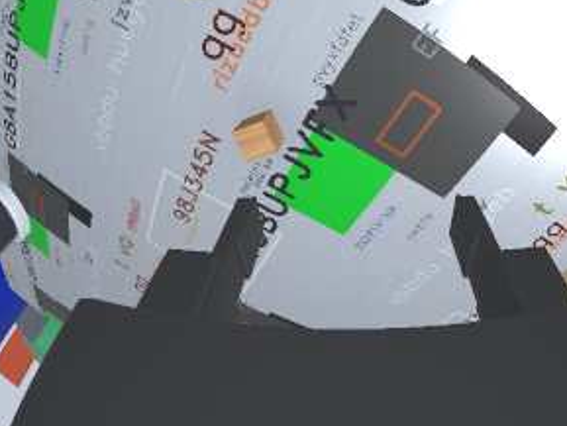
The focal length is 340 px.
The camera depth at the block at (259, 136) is 0.205 m.
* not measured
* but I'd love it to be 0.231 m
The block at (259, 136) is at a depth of 0.205 m.
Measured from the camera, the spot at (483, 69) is 0.165 m away.
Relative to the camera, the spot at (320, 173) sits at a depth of 0.235 m.
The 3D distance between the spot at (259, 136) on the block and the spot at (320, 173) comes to 0.054 m.
